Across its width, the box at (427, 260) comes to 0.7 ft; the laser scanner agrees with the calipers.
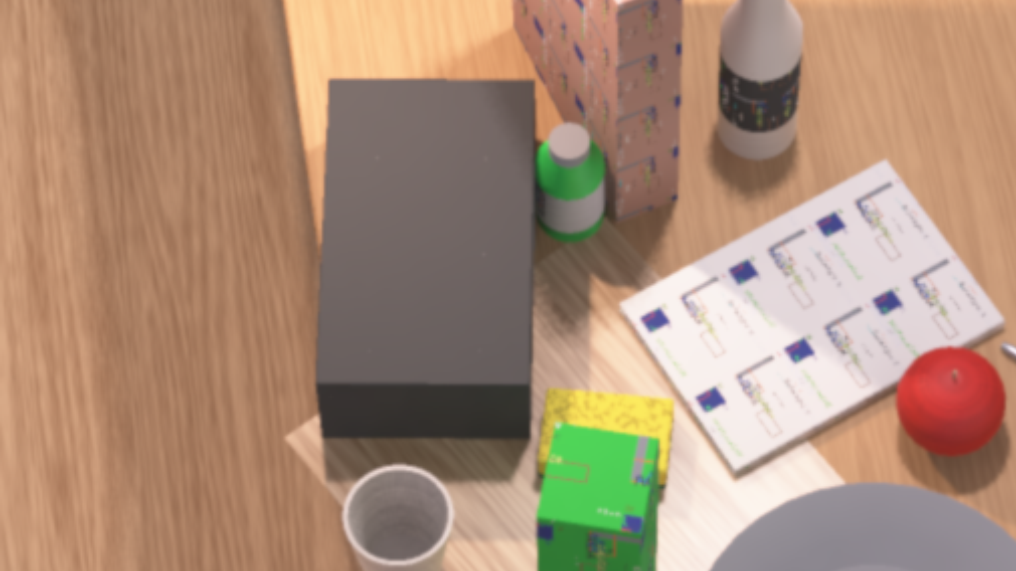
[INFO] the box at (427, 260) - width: 0.7 ft
